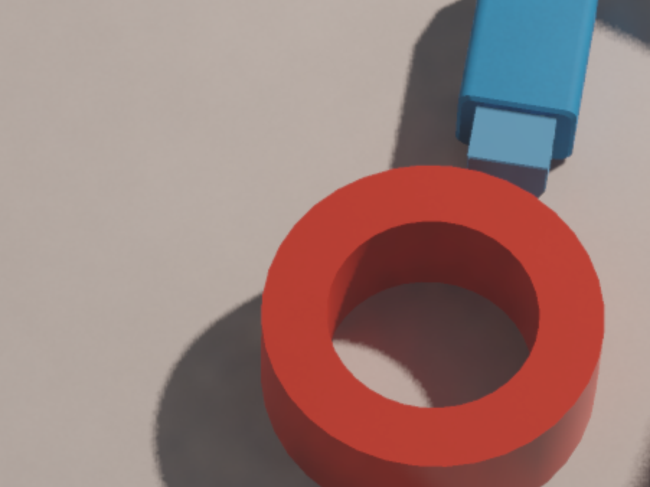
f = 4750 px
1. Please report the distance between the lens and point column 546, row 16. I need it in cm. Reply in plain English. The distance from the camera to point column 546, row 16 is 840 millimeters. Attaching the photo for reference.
I'll go with the given 84 cm.
